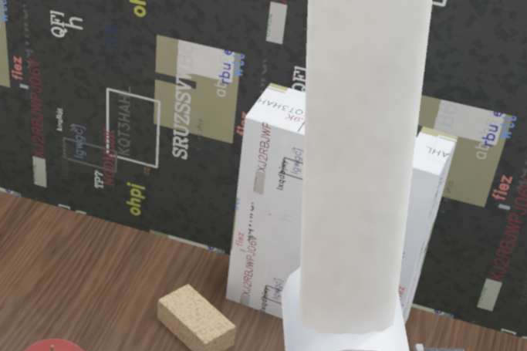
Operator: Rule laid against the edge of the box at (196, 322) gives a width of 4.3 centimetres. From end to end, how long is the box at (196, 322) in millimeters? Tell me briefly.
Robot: 73 mm.
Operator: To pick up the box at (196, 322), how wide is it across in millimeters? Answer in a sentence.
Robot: I'll go with the given 43 mm.
